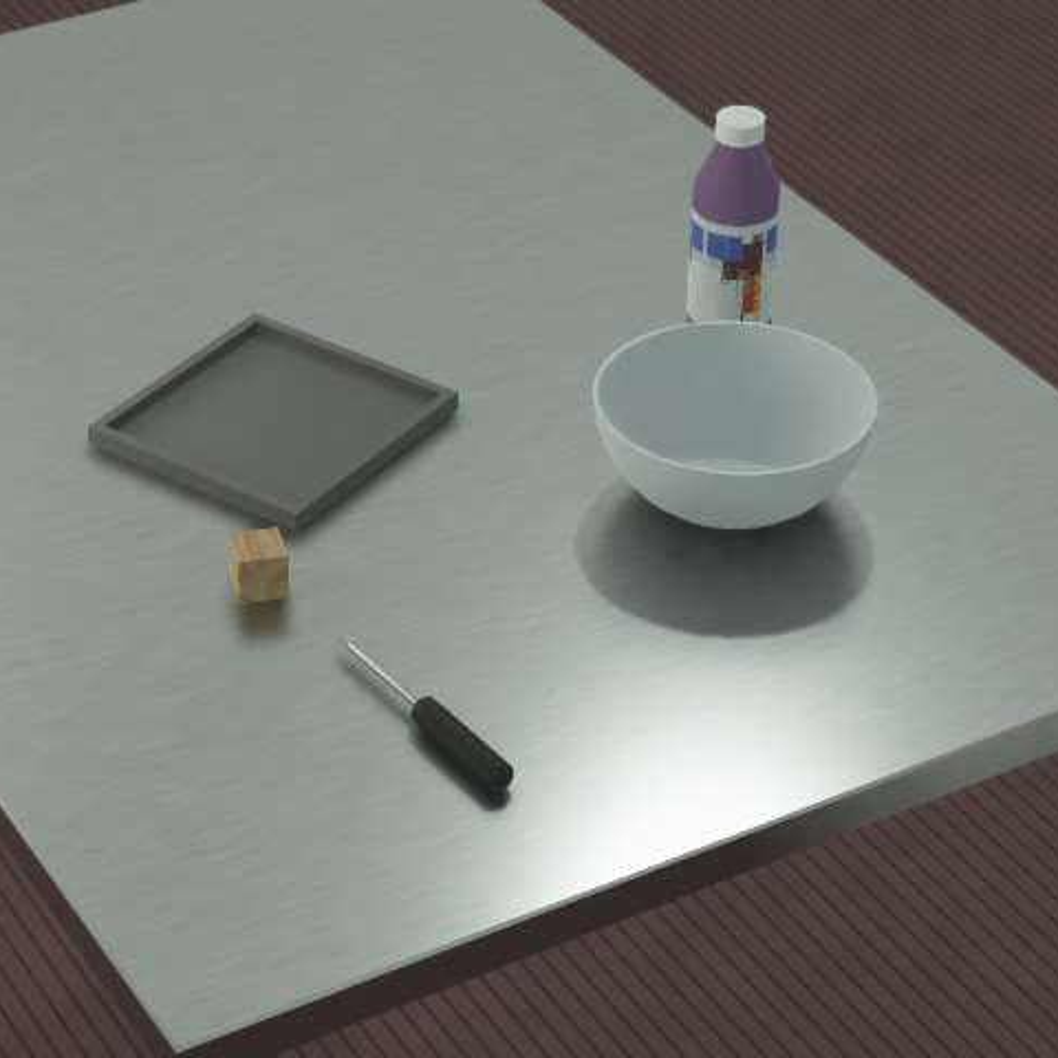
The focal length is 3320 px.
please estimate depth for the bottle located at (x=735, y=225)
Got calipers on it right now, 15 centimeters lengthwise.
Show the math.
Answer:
True span = 15.0 cm (from the question)
Edge pixels: (729, 320), (741, 107)
Span in pixels = √((741 − 729)² + (320 − 107)²) = 213 px
Depth = focal length × true span / span in pixels = 3320 × 15.0 / 213 = 233.8 cm
